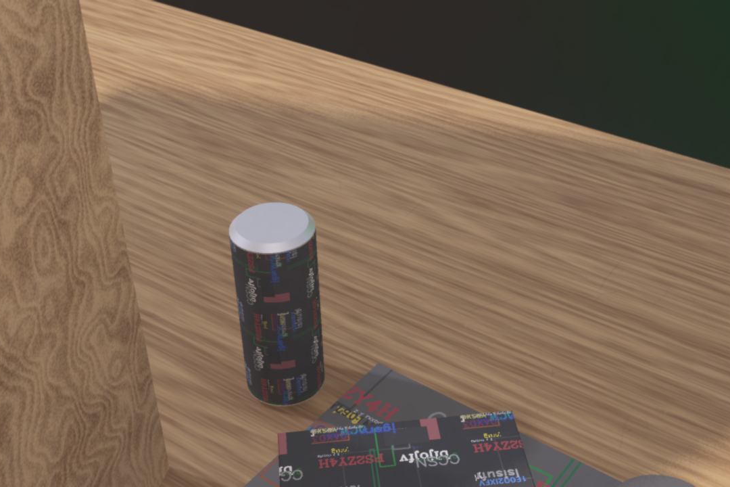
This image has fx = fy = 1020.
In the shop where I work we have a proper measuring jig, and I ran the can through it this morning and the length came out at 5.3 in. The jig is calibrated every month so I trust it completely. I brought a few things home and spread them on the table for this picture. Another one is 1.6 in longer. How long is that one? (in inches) 6.9 in
